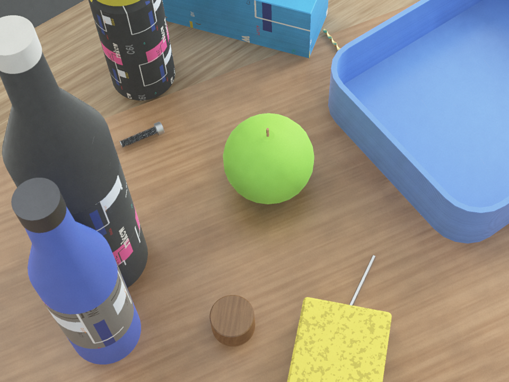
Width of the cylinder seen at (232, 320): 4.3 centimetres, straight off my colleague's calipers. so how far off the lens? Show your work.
True size ~ 4.3 cm (from the question)
Edge pixels: (211, 324), (254, 316)
Size in pixels = sqrt((254 - 211)**2 + (324 - 316)**2) = 44 px
Focal length ~ 830 px
Depth = focal length * true size / size in pixels = 830 * 4.3 / 44 = 81.1 cm
